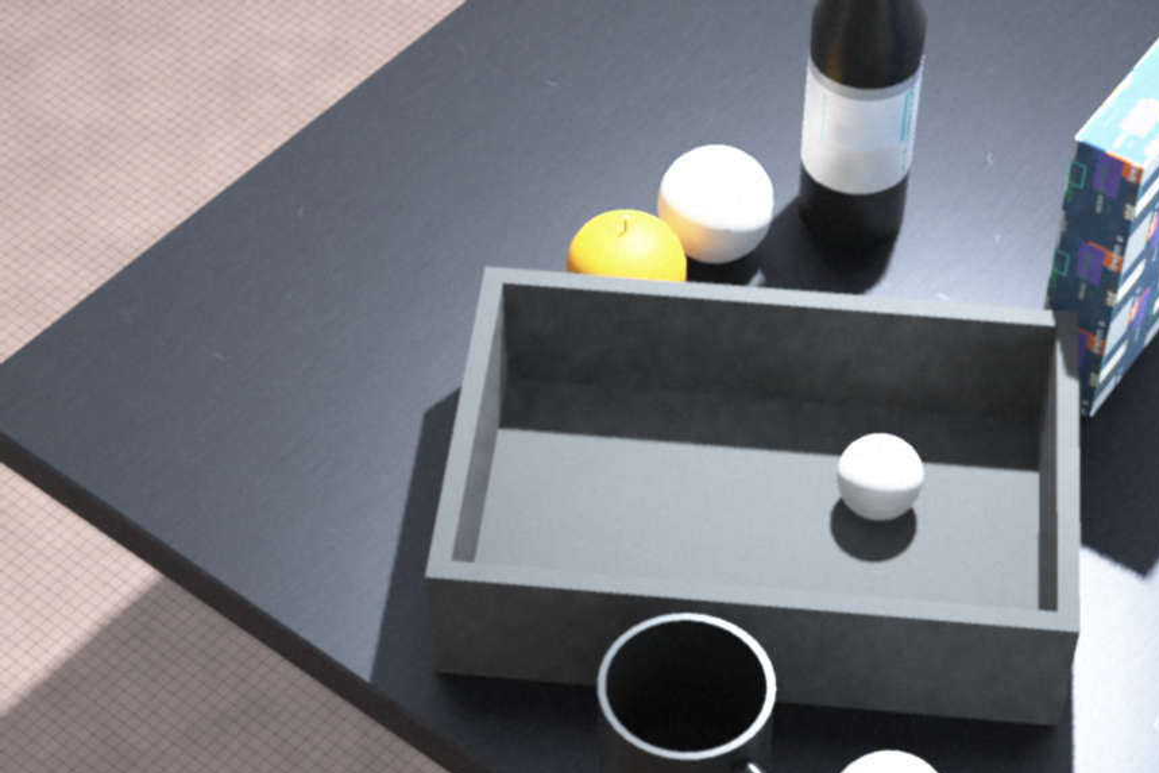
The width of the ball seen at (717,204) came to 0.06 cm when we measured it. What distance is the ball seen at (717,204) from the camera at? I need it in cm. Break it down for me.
0.06 cm can't be right, so I'll go by the picture.
Actual size ≈ 5.9 cm
Edge pixels: (673, 234), (762, 171)
Apparent size = √((762 − 673)² + (234 − 171)²) = 109 px
Focal length ≈ 2600 px
Depth = focal length × actual size / apparent size = 2600 × 5.9 / 109 = 140.7 cm
